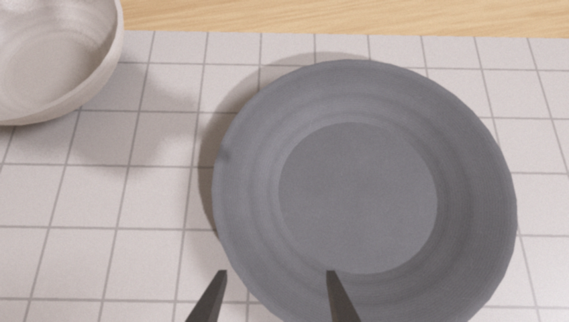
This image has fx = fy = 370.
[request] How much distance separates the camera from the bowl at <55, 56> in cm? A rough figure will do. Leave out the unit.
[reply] 26
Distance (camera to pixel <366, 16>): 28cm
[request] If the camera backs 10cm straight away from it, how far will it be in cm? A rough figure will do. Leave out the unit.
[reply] 38
